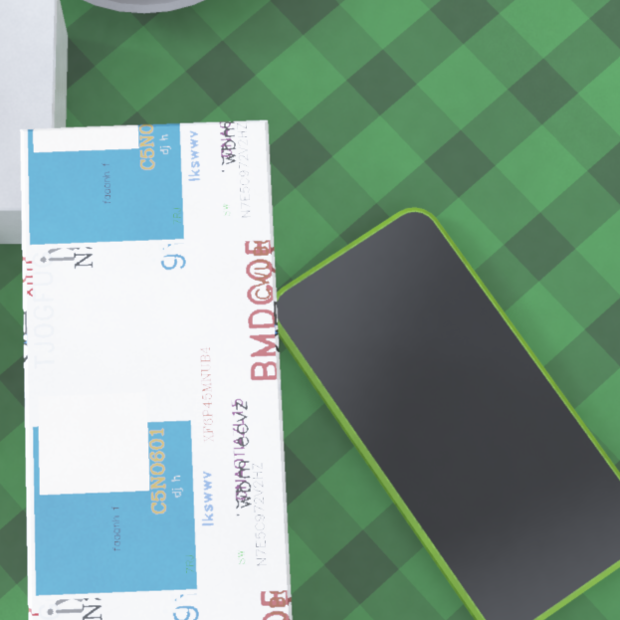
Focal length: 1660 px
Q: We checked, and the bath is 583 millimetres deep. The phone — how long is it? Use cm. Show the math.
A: Depth ~ 56.0 cm
Edge pixels: (341, 248), (580, 593)
Size in pixels = sqrt((580 - 341)**2 + (593 - 248)**2) = 420 px
Actual size = depth * size in pixels / focal length = 56.0 * 420 / 1660 = 14.2 cm
